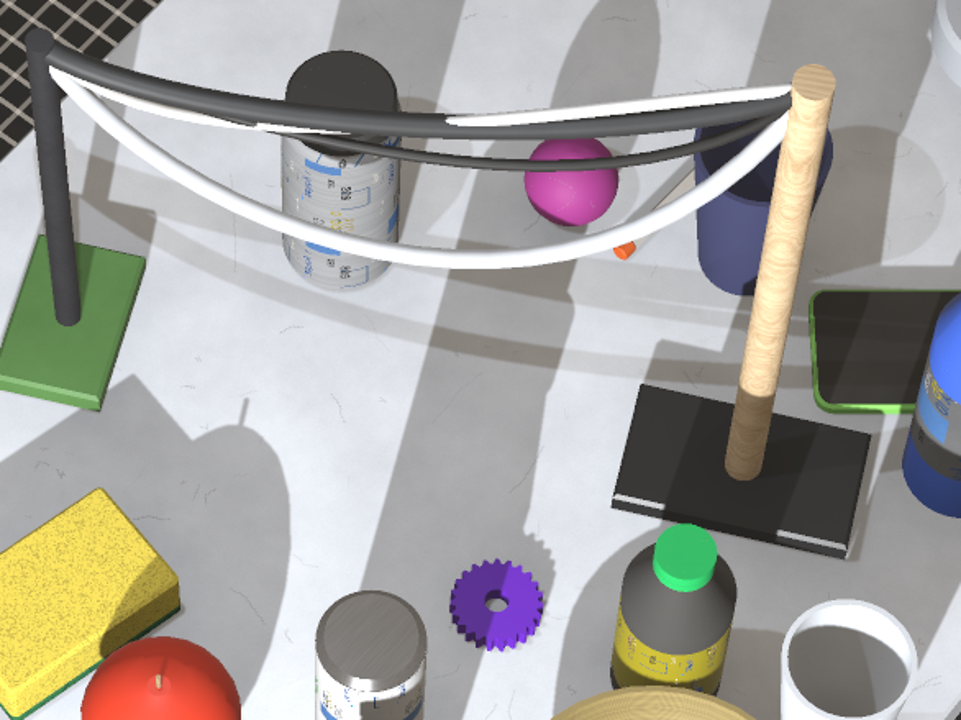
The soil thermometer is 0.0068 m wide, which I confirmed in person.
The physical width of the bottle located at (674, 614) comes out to 0.05 m.
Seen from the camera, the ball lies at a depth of 2.24 m.
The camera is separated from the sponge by 2.11 m.
